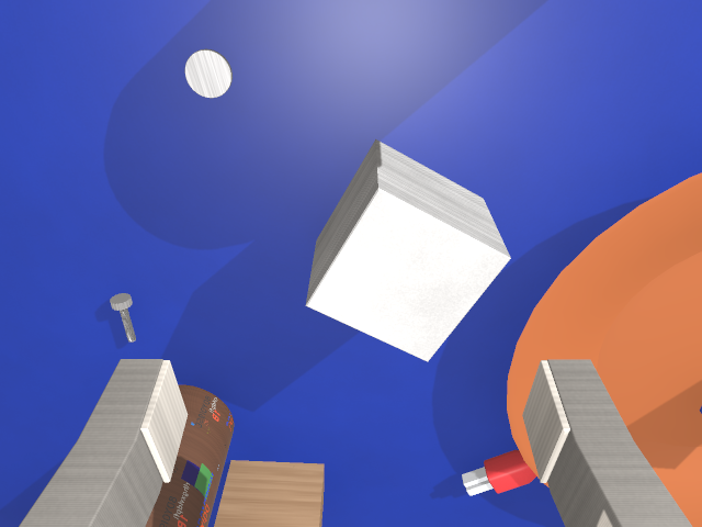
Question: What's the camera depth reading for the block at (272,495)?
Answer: 311 millimeters

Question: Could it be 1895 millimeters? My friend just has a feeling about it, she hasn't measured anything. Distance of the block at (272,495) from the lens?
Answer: 311 millimeters

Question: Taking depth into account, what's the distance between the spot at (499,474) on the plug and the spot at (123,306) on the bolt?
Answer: 221 millimeters

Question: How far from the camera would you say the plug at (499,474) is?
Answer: 313 millimeters

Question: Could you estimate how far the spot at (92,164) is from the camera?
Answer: 241 millimeters

